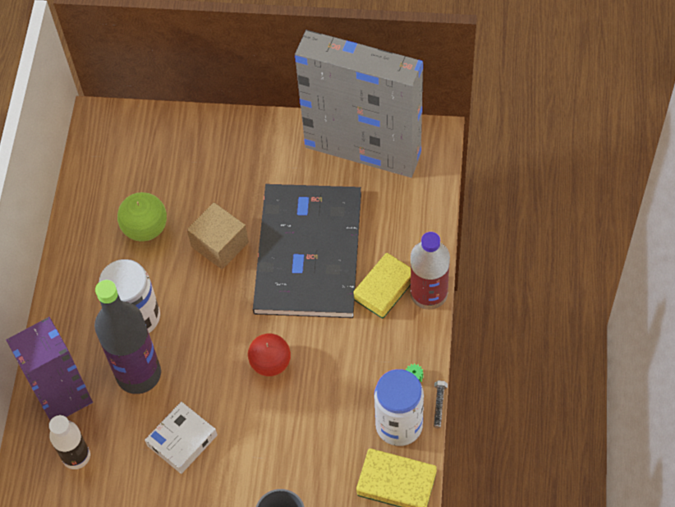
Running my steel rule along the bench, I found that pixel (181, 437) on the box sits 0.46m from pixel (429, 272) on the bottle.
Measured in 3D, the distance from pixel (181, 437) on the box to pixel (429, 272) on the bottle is 0.46m.
